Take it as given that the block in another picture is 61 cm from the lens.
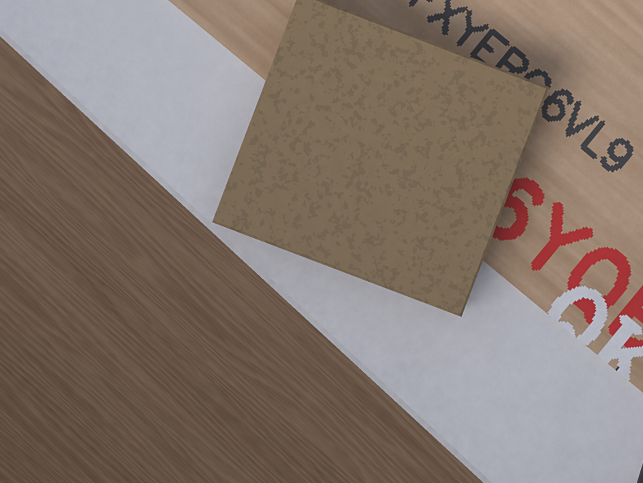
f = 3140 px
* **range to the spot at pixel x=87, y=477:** 188.1 cm.
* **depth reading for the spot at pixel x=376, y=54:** 100.8 cm.
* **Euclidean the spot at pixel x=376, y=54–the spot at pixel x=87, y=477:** 91 cm.
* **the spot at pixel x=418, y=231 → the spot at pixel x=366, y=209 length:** 1.8 cm.
